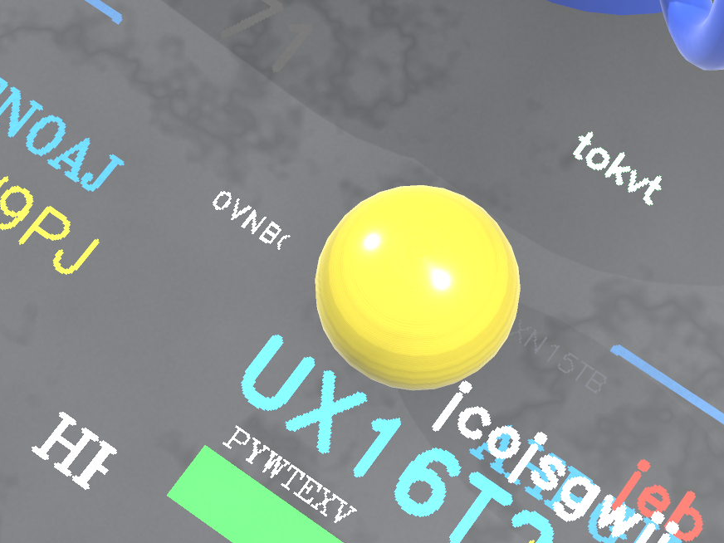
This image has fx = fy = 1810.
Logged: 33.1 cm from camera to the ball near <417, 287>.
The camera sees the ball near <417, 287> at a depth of 33.1 cm.
